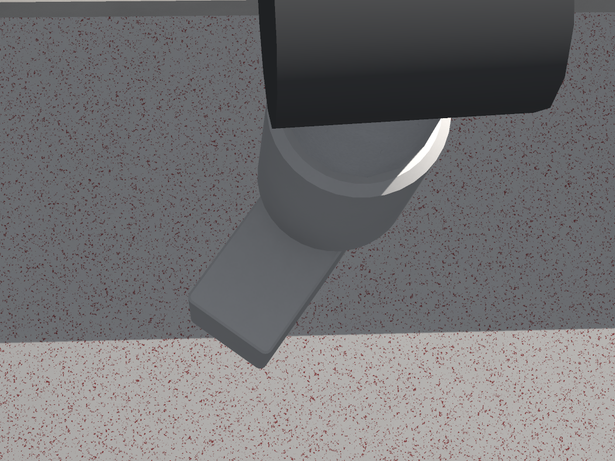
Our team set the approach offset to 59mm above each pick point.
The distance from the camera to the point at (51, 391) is 1329mm.
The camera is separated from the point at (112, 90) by 1405mm.
